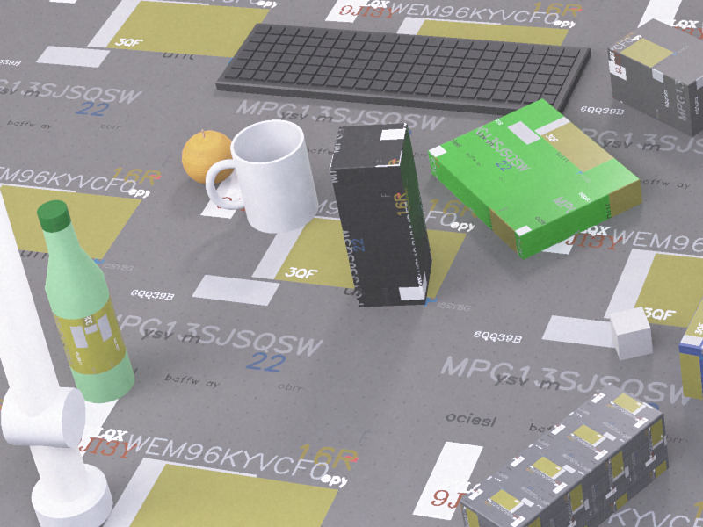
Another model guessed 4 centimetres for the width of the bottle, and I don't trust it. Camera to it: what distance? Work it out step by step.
Actual span ≈ 5.8 cm
Opposite edges: (52, 309), (108, 292)
Span in the image = sqrt((108 - 52)^2 + (309 - 292)^2) = 59 px
Focal length ≈ 2230 px
Distance = focal length * actual span / span in the image = 2230 * 5.8 / 59 = 219.2 cm
